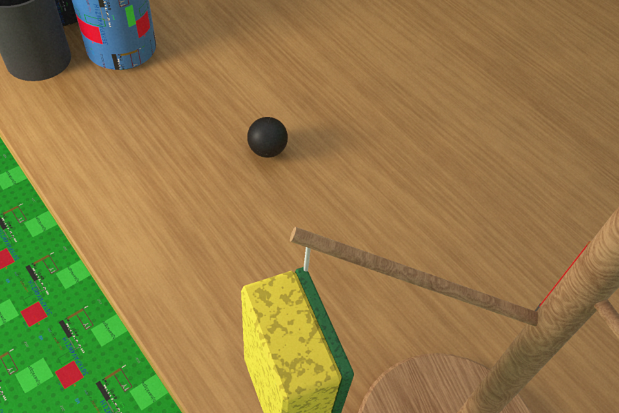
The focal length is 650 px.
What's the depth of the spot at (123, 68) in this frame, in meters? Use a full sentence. Measured from the camera, the spot at (123, 68) is 0.75 meters away.
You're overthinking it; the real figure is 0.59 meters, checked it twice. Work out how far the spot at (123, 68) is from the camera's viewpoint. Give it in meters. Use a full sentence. The distance from the camera to the spot at (123, 68) is 0.59 meters.
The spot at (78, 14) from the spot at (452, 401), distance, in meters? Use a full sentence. From the spot at (78, 14) to the spot at (452, 401) it is 0.43 meters.
